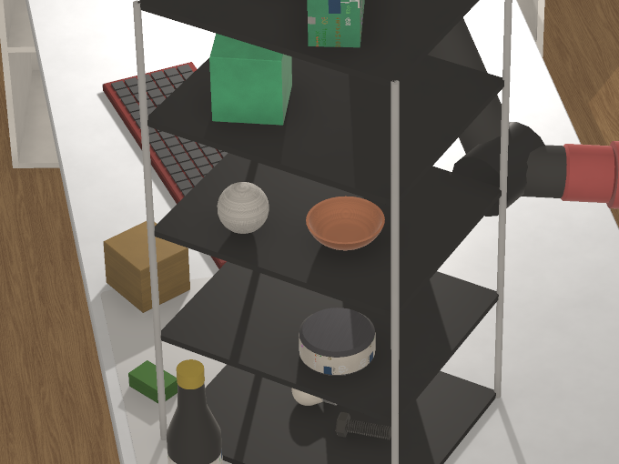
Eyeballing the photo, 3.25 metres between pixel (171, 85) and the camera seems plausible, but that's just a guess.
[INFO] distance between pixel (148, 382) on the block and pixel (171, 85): 0.62 metres
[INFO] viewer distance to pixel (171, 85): 3.99 metres
